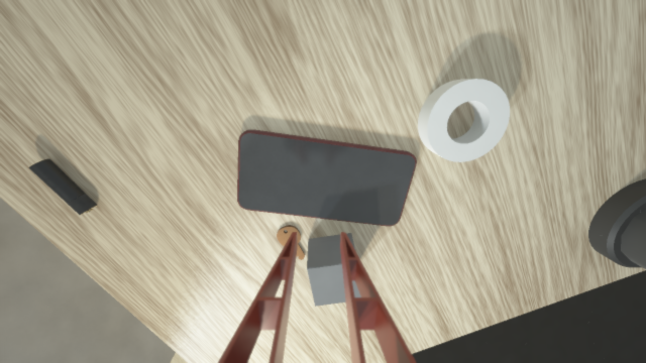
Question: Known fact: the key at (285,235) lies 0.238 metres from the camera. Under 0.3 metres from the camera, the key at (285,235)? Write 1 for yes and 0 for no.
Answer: 1

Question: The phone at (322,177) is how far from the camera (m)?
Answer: That's 0.212 metres.

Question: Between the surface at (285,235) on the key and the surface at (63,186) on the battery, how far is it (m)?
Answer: Straight line: 0.187 metres.

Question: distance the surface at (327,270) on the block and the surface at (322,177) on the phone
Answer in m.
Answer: It comes to 0.077 metres.

